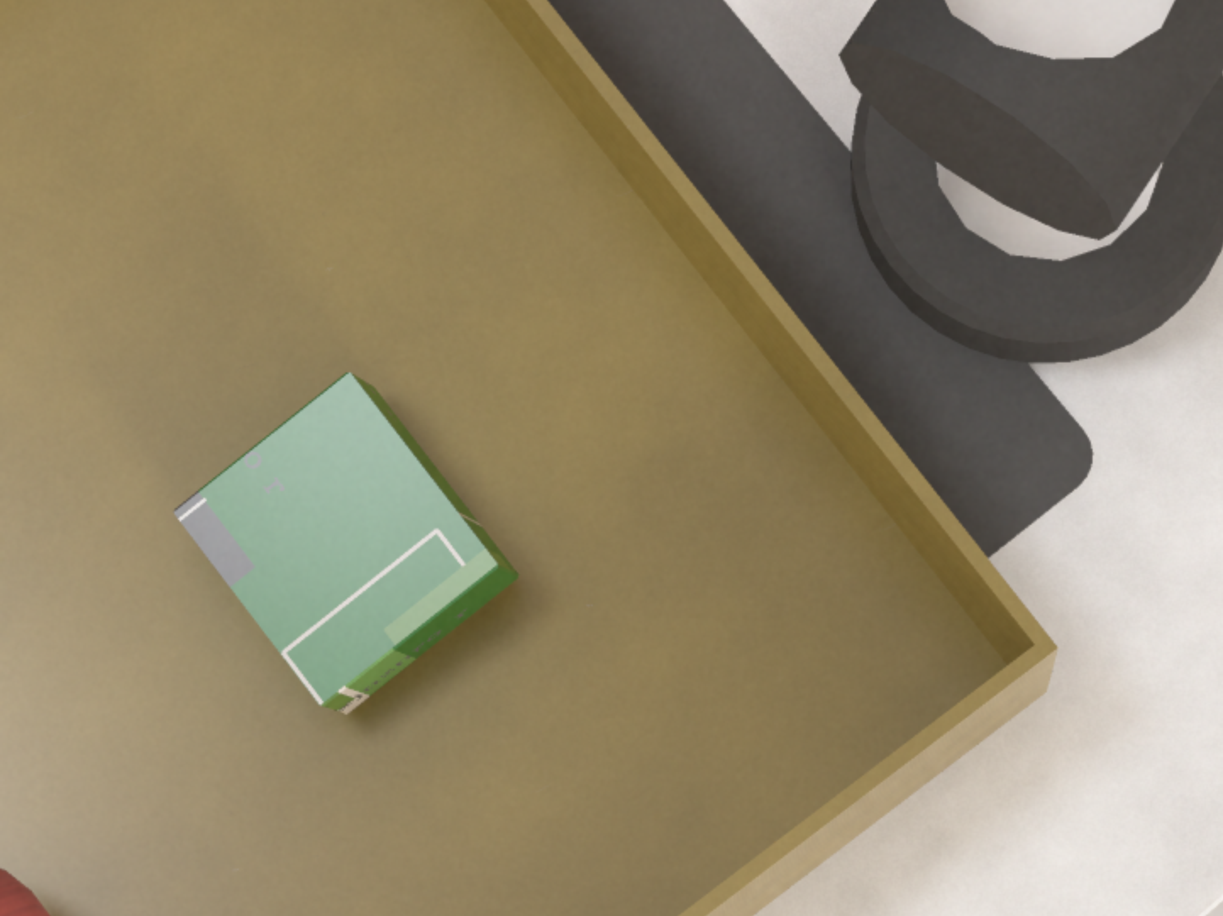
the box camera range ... 167 cm
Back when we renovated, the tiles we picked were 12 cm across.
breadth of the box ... 7 cm
